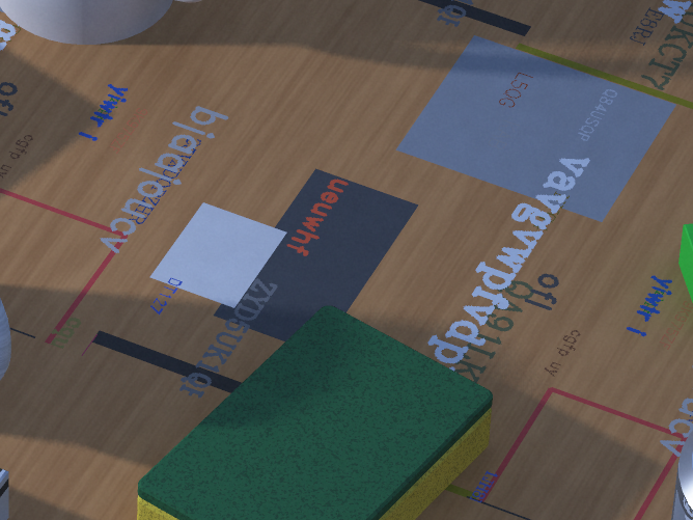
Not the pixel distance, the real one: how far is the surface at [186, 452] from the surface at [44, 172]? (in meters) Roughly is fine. I'd say 0.2 meters.
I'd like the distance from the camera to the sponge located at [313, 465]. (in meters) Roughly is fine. Around 1.9 meters.
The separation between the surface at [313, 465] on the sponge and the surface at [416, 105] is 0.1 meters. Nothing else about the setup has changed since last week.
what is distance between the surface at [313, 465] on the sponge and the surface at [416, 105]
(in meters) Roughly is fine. 0.1 meters, going by the figure you gave.
